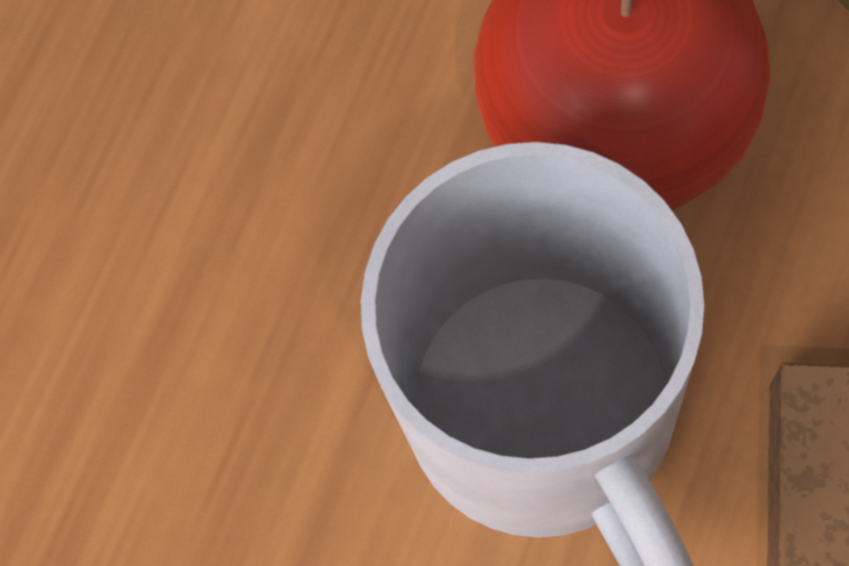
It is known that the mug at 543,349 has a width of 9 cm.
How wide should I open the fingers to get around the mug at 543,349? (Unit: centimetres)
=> 9 cm wide.
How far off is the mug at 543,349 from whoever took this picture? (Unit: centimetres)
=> 63 cm.
